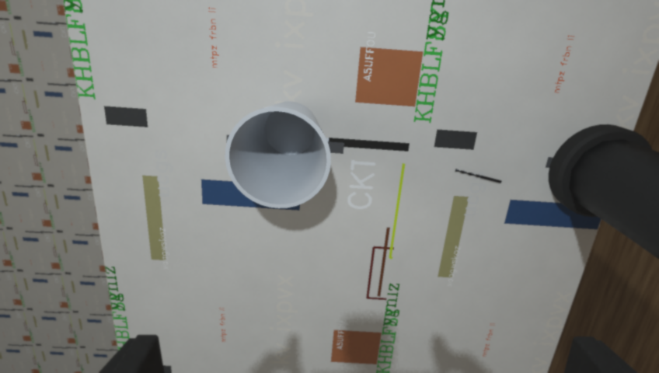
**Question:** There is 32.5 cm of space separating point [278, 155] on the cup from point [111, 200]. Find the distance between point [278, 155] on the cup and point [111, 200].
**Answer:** 32.5 cm

